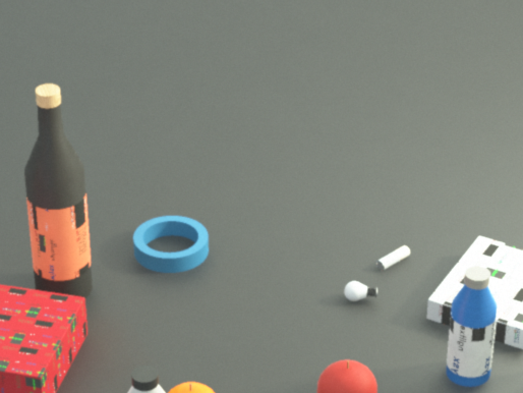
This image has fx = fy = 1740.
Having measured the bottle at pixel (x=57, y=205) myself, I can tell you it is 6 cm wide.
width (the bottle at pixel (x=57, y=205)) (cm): 6
